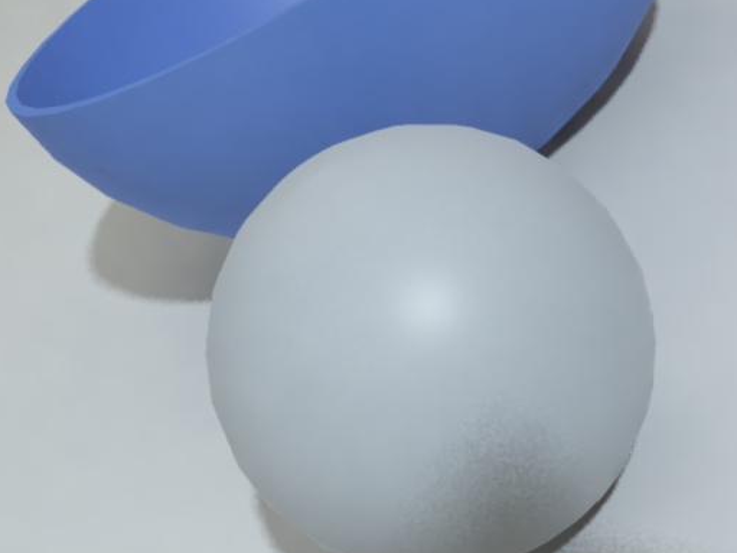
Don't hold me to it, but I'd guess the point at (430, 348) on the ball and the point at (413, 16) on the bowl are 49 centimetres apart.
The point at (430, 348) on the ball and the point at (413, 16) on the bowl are 10.3 centimetres apart.
